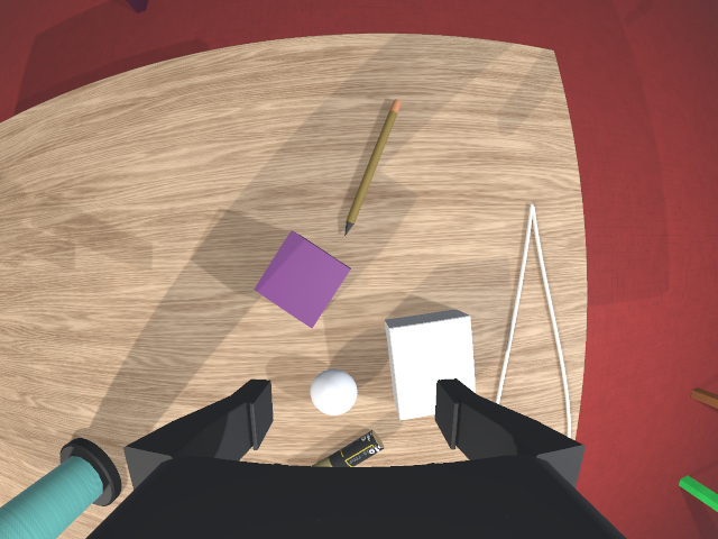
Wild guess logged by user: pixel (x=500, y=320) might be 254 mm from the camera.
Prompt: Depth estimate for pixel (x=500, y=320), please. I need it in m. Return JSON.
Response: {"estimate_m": 0.312}

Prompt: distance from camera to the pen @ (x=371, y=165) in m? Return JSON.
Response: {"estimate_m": 0.299}

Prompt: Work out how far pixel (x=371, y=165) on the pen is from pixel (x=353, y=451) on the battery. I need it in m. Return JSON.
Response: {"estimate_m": 0.253}

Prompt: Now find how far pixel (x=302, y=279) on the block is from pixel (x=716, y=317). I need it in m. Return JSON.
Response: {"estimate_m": 2.125}

